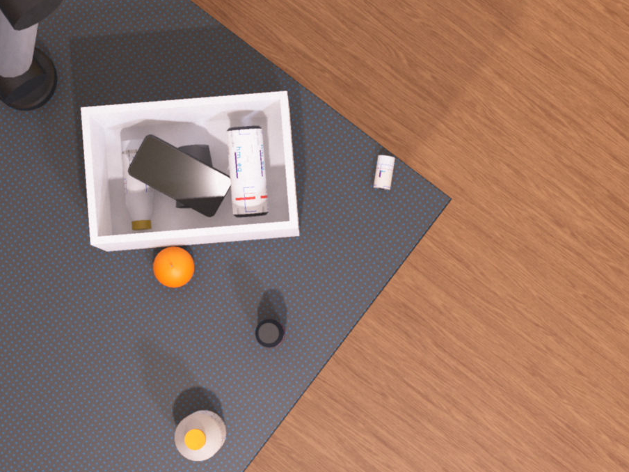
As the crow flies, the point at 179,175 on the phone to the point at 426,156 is 1.1 m.
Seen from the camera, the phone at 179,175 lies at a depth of 2.33 m.
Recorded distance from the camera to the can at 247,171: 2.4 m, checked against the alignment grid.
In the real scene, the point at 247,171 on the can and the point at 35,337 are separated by 0.45 m, point to point.
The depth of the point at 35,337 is 2.52 m.
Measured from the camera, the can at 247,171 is 2.4 m away.
